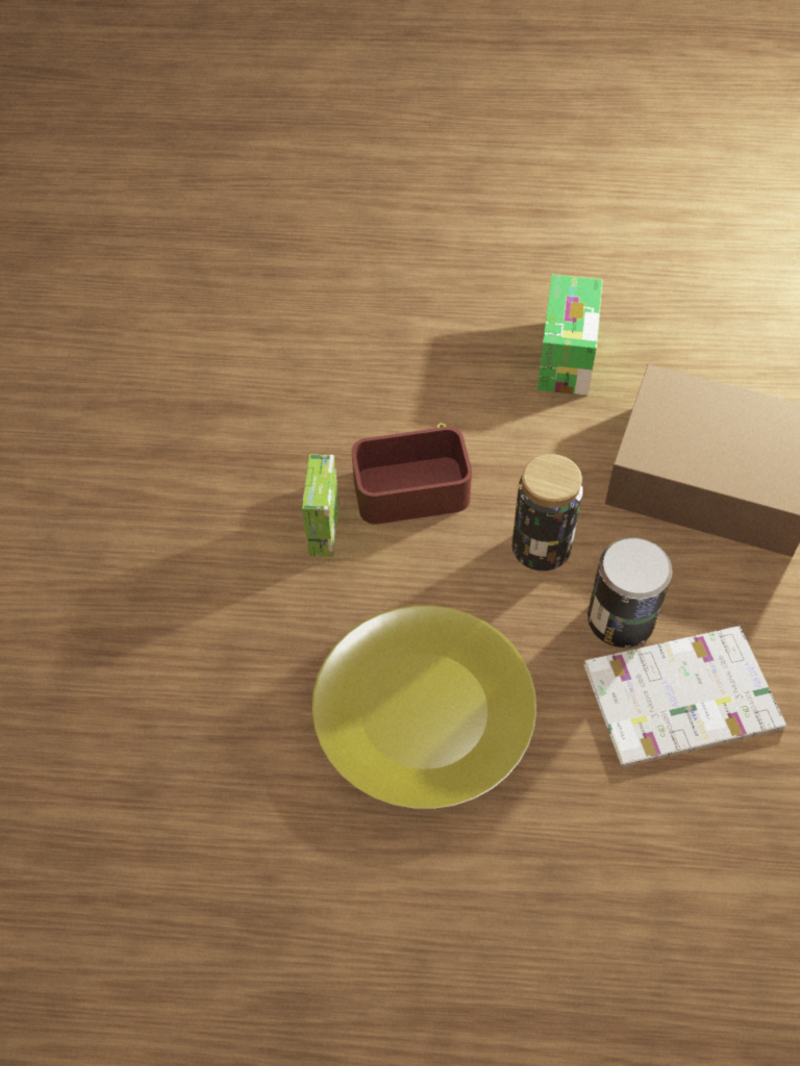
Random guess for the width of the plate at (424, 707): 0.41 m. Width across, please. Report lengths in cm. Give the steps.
Distance from the camera ≈ 117.9 cm
Edges: (313, 707), (535, 707)
Size in the image = 535 − 313 = 222 px
Focal length ≈ 1150 px
Real size = distance from the camera × size in the image / focal length = 117.9 × 222 / 1150 = 22.8 cm
